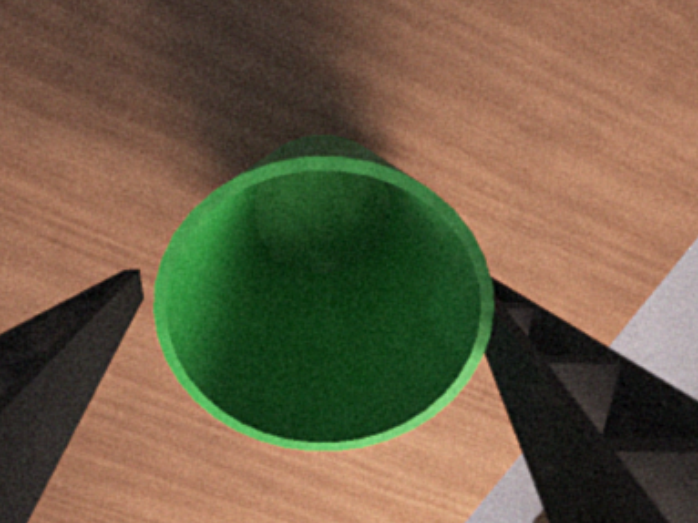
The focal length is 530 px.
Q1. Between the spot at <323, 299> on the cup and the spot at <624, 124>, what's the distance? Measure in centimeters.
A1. ~13 cm

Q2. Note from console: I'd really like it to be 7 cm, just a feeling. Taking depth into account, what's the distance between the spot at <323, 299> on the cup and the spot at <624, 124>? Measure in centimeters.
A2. ~13 cm

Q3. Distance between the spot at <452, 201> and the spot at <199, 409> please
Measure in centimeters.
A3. ~15 cm

